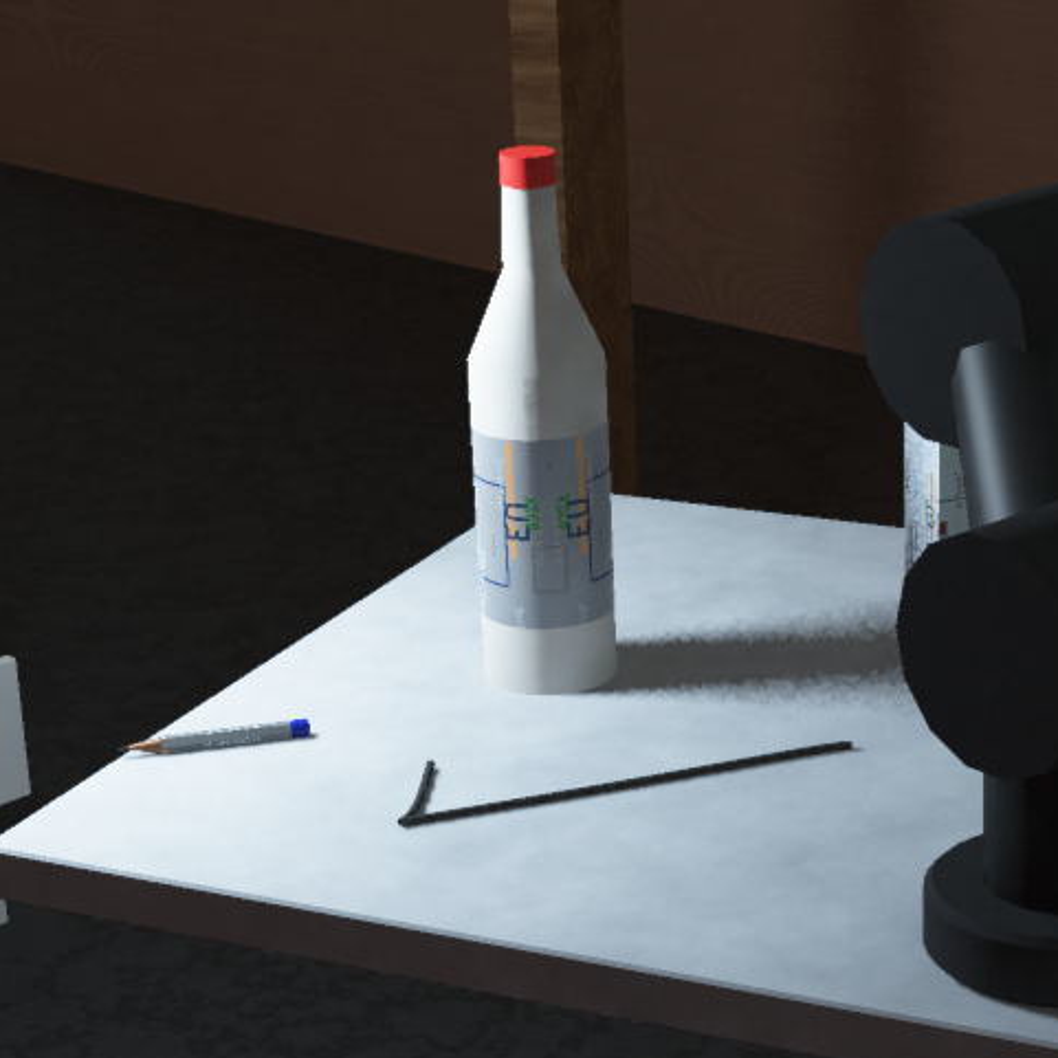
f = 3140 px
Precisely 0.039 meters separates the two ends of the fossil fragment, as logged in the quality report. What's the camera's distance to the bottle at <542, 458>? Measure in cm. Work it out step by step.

Real size ~ 30.6 cm
Endpoints: (527, 146), (550, 693)
Apparent size = sqrt((550 - 527)**2 + (693 - 146)**2) = 547 px
Distance from the camera = focal length * real size / apparent size = 3140 * 30.6 / 547 = 175.7 cm
